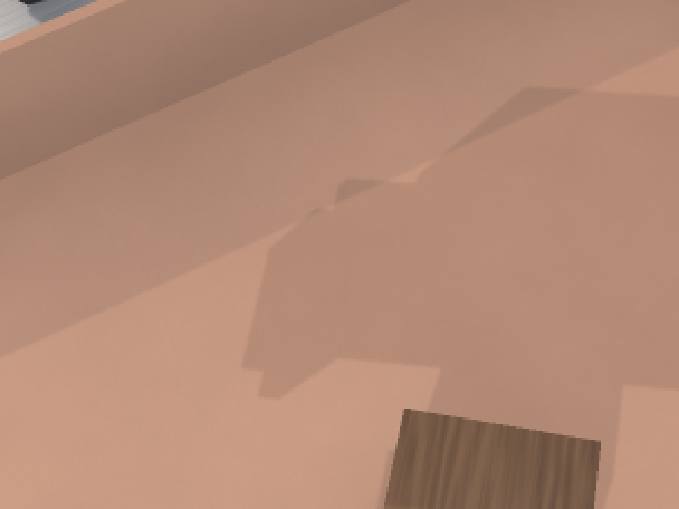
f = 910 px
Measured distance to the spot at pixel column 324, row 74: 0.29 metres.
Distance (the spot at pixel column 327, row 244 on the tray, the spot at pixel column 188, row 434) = 0.07 metres
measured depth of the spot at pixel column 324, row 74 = 0.29 metres
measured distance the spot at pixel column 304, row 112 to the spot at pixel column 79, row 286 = 0.09 metres
